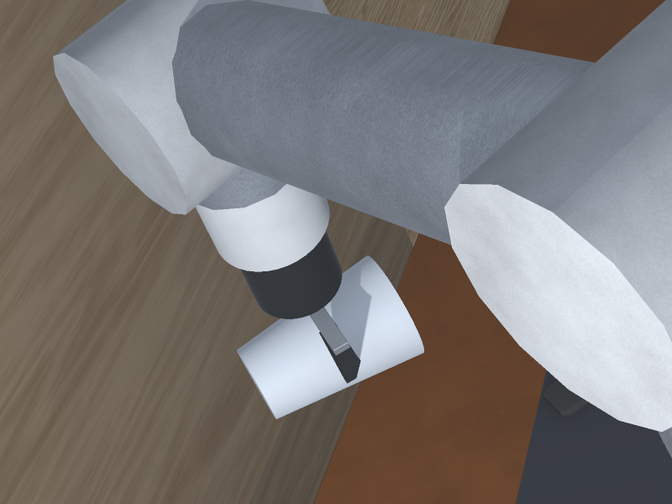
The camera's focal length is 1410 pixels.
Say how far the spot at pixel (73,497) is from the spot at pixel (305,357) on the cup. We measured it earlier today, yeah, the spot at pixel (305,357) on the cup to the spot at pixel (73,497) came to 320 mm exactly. 320 mm
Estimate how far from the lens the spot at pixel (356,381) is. 810 mm
